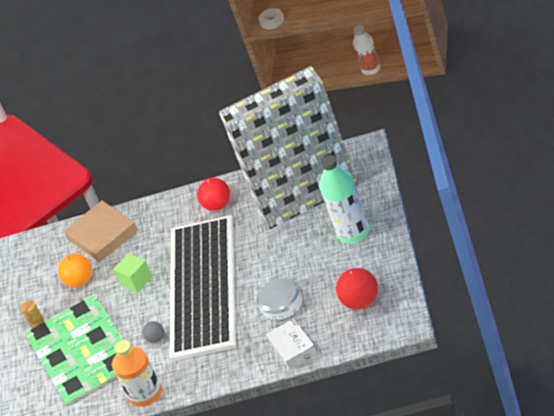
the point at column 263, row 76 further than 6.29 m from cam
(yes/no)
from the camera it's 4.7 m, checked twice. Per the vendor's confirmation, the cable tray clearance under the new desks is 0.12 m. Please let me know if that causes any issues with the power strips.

No

